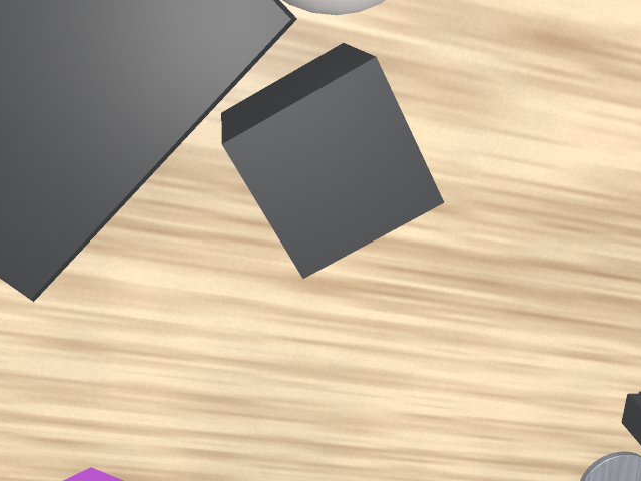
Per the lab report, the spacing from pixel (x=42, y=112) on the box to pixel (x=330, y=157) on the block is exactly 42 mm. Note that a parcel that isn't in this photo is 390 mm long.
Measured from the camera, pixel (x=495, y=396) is 154 mm away.
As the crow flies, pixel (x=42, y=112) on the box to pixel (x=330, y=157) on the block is 42 mm.
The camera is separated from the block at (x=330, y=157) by 97 mm.
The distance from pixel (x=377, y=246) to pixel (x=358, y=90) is 47 mm.
